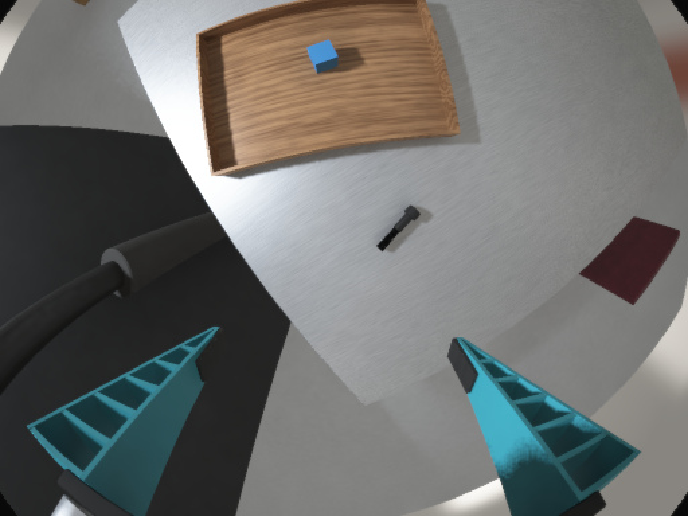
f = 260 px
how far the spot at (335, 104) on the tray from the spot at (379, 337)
324 millimetres.

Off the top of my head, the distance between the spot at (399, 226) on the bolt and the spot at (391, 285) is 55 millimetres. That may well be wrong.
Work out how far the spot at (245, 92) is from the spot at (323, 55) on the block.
108 millimetres.

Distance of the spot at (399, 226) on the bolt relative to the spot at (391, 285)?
85 millimetres.

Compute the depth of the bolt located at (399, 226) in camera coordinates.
306 millimetres.

